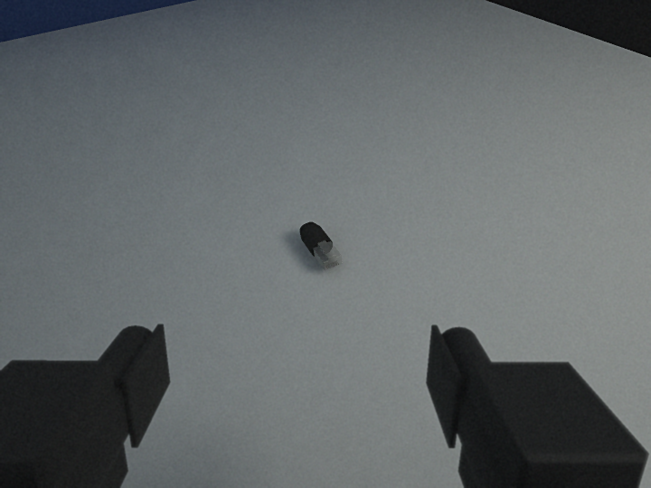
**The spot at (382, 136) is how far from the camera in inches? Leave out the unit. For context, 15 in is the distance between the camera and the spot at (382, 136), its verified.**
15

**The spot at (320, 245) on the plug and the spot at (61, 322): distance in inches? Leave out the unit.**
6

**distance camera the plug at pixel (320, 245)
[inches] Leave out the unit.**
10.7

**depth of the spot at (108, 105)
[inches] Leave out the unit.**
19.8

